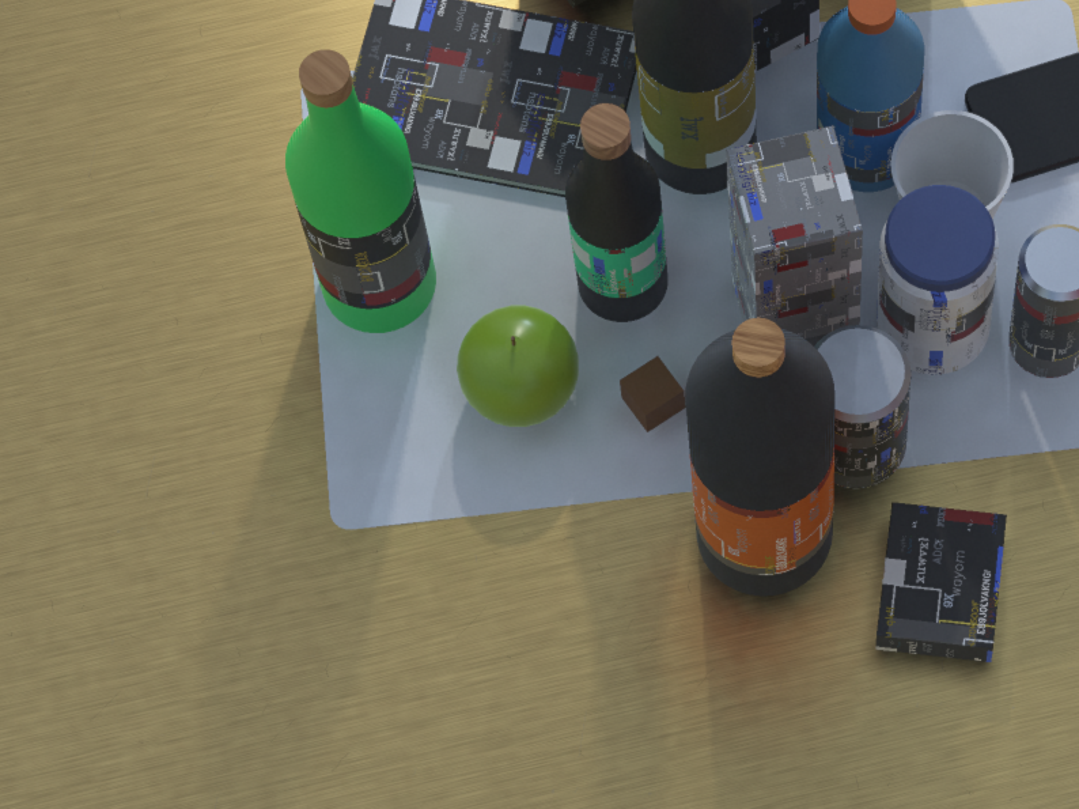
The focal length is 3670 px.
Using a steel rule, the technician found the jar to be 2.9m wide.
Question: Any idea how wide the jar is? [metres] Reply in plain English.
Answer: Roughly 0.07m. The 2.9m figure must have the wrong number or unit.

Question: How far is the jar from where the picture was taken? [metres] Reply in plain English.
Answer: 2.28m.

